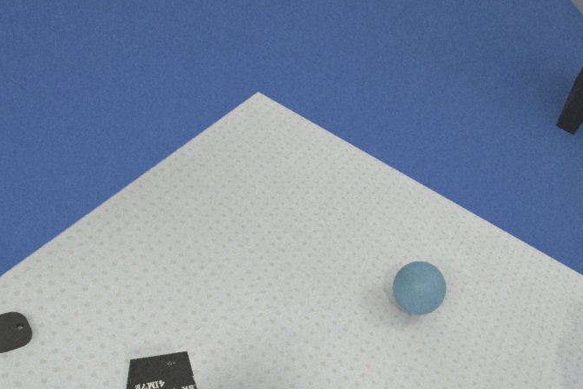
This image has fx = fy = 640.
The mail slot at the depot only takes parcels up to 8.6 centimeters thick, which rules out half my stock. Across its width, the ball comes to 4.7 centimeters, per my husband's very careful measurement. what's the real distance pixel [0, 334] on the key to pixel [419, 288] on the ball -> ~32 centimeters
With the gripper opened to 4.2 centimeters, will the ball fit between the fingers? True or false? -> False
